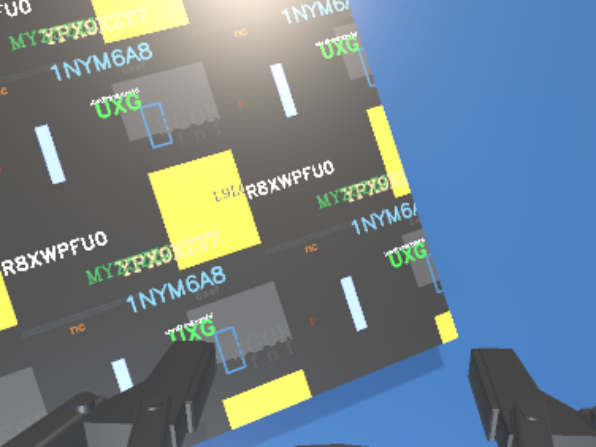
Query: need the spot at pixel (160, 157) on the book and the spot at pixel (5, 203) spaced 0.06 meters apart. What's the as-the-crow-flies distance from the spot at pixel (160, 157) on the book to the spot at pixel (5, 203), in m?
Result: 0.05 meters
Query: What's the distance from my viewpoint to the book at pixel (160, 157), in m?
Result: 0.18 meters
